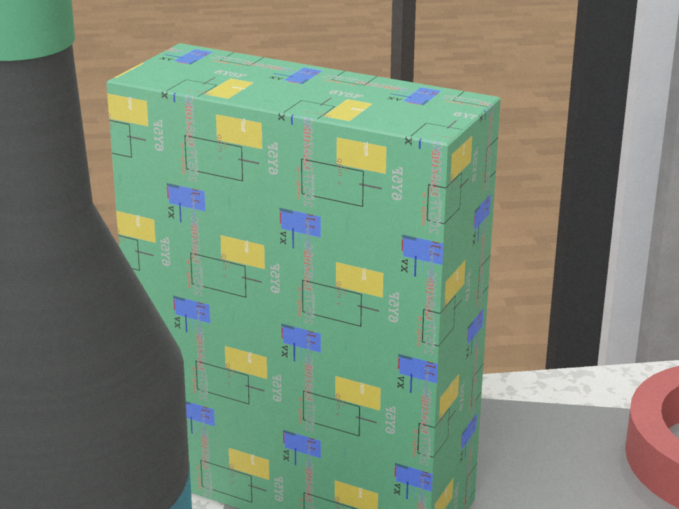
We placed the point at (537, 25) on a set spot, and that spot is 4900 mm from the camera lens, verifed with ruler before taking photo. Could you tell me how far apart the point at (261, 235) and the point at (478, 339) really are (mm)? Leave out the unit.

120

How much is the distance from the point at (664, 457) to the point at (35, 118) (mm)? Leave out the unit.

437

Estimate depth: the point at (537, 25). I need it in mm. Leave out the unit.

4900

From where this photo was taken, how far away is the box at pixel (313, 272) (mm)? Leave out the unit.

613

